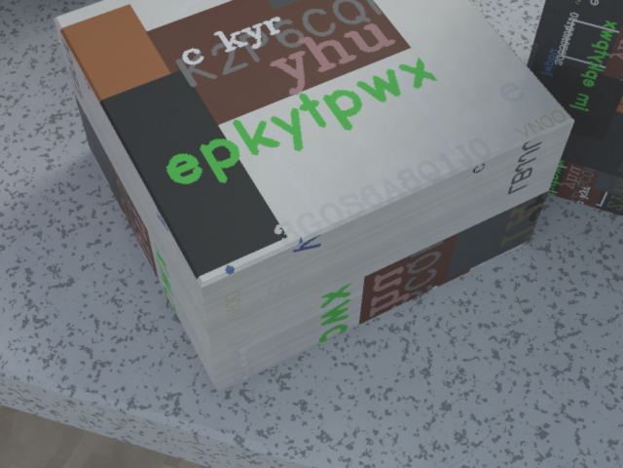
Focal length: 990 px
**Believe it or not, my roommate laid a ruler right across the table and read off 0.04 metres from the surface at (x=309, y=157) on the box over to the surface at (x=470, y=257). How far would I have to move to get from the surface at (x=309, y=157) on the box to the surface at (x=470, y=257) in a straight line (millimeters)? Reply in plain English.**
No need to estimate: it's 40 millimeters.

